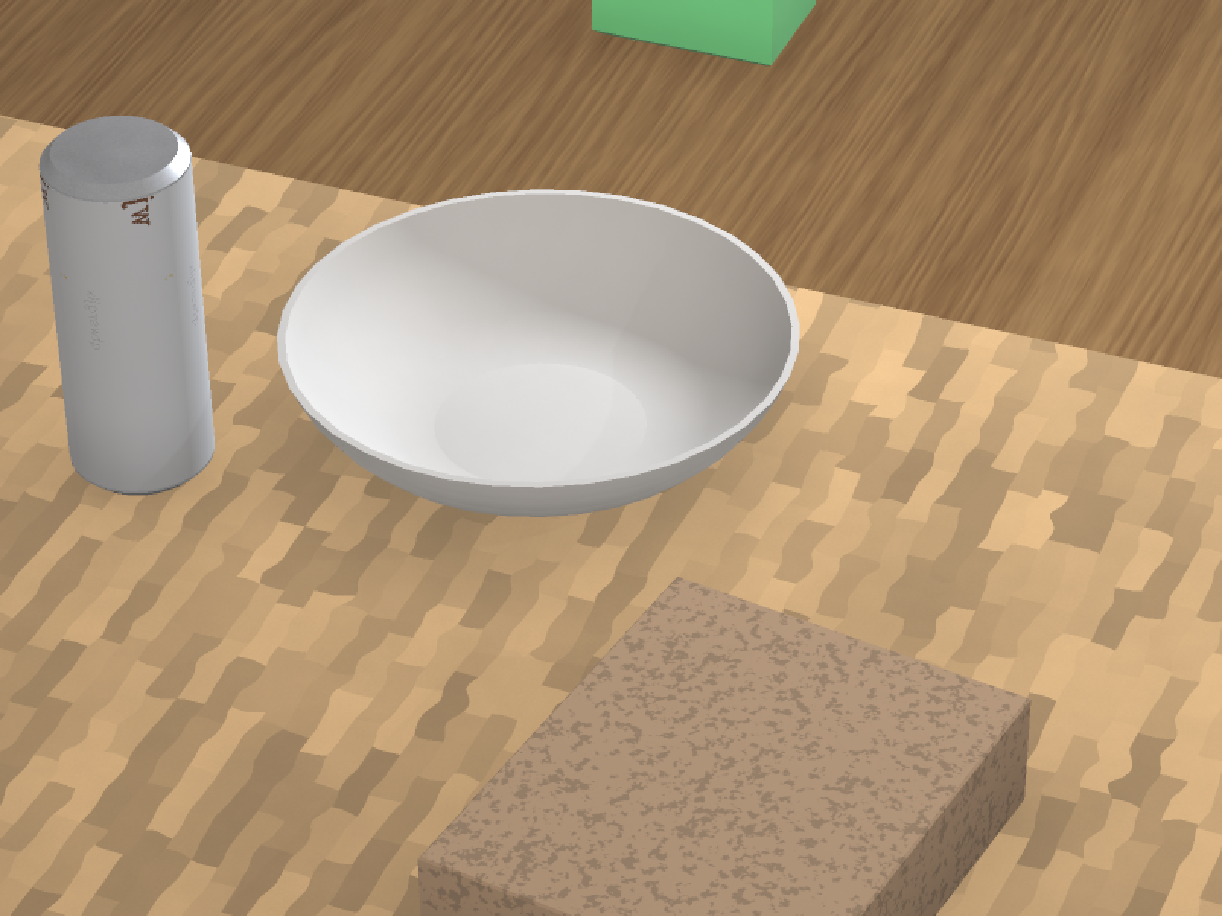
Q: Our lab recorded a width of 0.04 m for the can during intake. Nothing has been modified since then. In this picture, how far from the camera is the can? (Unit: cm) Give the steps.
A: Real size = 4.0 cm (from the question)
Opposite edges: (55, 312), (202, 298)
Size in pixels = √((202 - 55)² + (312 - 298)²) = 148 px
Focal length ≈ 4230 px
Depth = focal length · real size / size in pixels = 4230 · 4.0 / 148 = 114.3 cm
